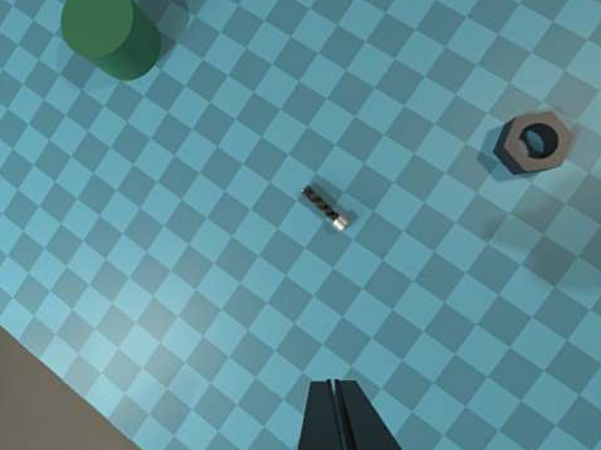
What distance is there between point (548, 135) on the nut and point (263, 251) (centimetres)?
About 14.8 cm apart.

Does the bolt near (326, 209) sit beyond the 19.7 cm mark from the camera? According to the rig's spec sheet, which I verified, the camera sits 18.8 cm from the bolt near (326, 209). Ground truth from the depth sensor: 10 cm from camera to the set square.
No.

